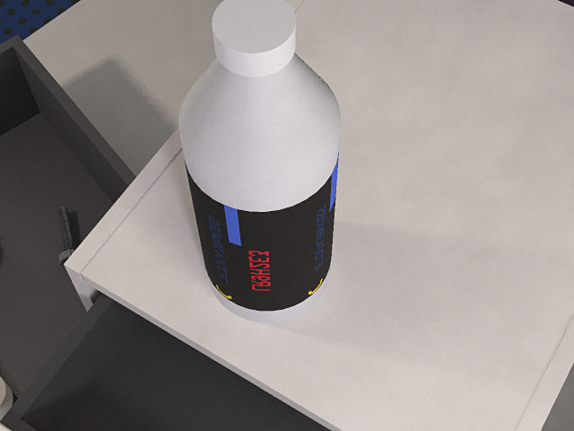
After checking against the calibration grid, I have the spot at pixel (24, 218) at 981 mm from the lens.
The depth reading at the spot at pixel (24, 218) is 981 mm.
